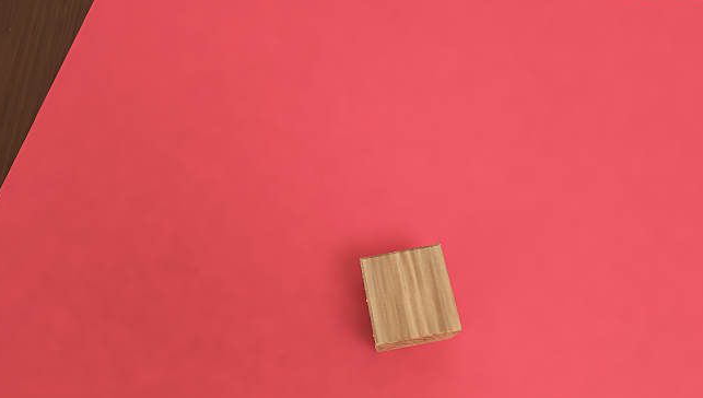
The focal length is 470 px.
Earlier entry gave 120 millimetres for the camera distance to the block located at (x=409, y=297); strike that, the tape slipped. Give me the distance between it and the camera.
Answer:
Around 157 millimetres.
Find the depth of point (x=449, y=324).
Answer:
Around 153 millimetres.
